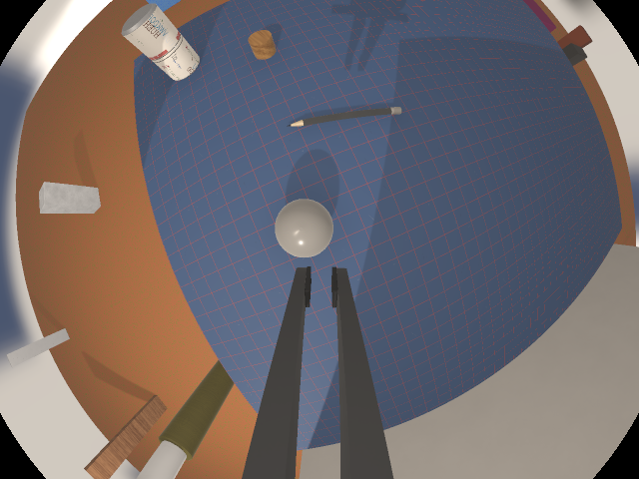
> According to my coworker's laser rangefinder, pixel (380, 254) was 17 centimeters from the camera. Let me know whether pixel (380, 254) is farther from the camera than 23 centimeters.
No
